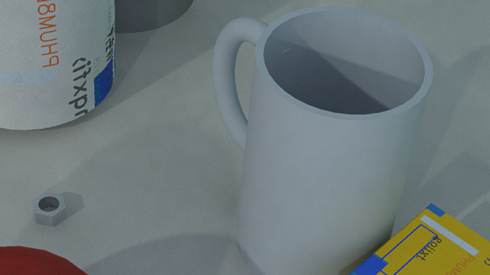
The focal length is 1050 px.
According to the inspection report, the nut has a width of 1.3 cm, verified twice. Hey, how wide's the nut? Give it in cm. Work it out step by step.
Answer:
Physical size = 1.3 cm (your figure)
So the width is 1.3 cm.
